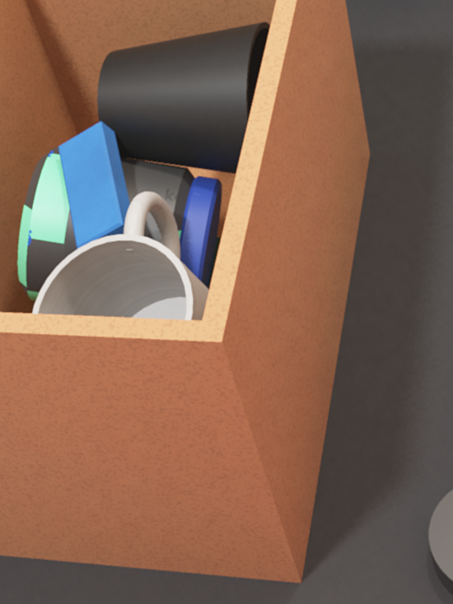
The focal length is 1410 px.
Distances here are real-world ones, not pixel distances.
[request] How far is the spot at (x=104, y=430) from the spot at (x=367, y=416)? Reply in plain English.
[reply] The distance is about 200 mm.
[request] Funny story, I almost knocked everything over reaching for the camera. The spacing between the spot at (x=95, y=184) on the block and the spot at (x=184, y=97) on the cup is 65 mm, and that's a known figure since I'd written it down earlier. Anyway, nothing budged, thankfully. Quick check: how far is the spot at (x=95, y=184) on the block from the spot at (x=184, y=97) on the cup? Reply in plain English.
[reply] It comes to 65 mm.
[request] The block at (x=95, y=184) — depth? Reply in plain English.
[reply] 726 mm from the camera.
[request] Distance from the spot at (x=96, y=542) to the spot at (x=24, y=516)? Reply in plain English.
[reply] Straight line: 41 mm.
